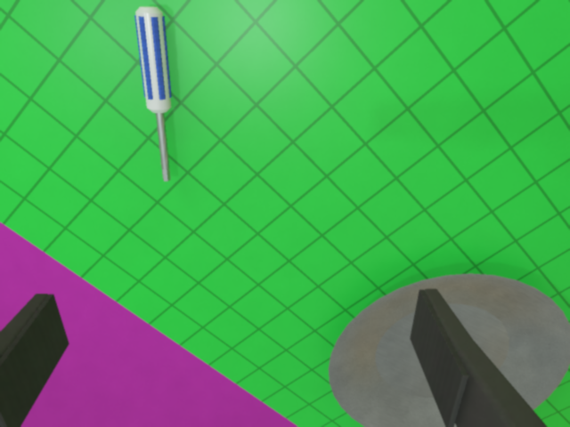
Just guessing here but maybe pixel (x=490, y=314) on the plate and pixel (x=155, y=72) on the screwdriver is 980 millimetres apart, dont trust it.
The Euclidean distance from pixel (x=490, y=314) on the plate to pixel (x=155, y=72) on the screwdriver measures 354 millimetres.
